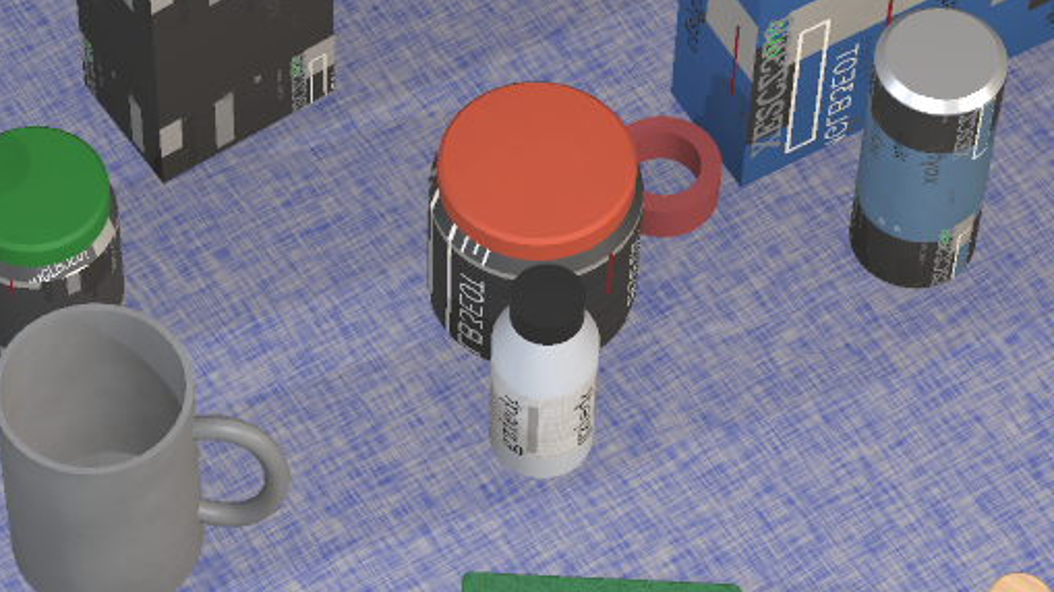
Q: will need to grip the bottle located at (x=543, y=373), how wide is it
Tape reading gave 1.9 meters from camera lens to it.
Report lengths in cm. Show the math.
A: Distance from the camera = 190.0 cm, as given
Edges: (491, 368), (596, 372)
Size in the image = sqrt((596 - 491)^2 + (372 - 368)^2) = 105 px
Focal length: about 4820 px
Actual size = distance from the camera * size in the image / focal length = 190.0 * 105 / 4820 = 4.1 cm
